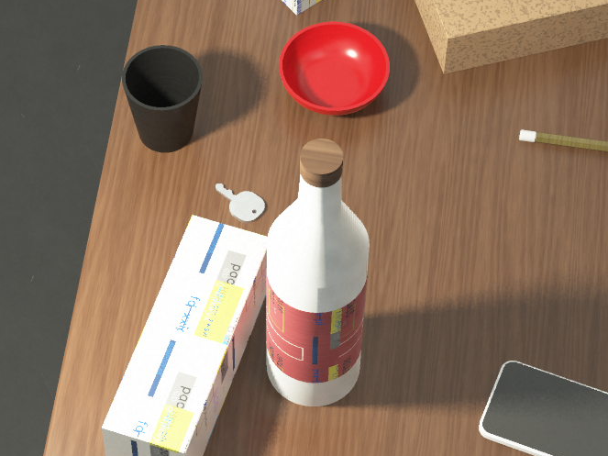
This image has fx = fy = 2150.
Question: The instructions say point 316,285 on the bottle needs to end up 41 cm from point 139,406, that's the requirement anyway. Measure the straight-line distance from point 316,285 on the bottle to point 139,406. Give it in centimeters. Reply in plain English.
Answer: Around 18 cm, point to point.

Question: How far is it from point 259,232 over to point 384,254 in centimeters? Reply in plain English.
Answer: Around 11 cm, point to point.

